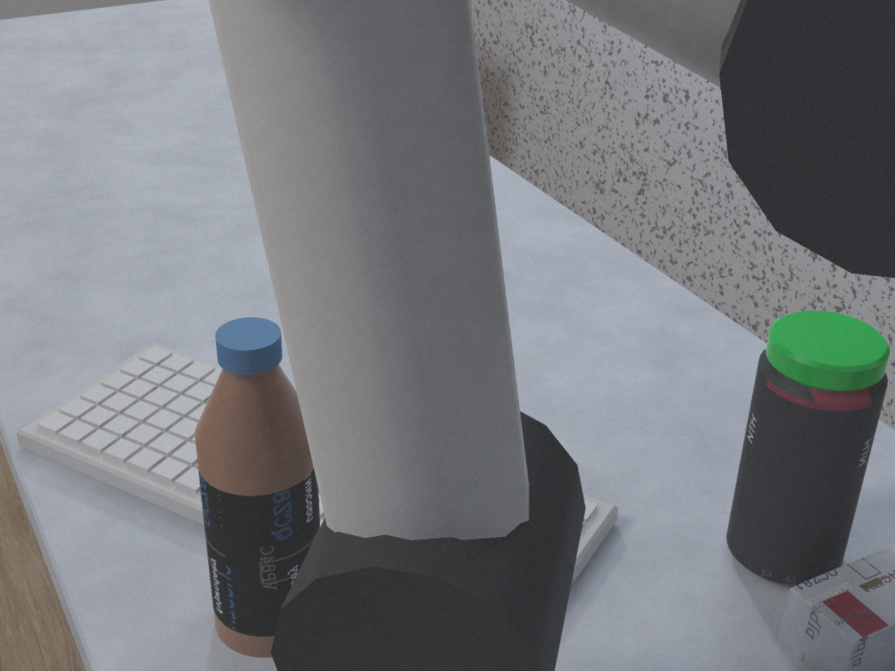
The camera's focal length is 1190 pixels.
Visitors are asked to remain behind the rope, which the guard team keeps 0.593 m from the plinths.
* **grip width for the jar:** 0.063 m
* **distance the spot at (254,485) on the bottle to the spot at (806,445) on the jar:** 0.281 m
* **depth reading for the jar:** 0.61 m
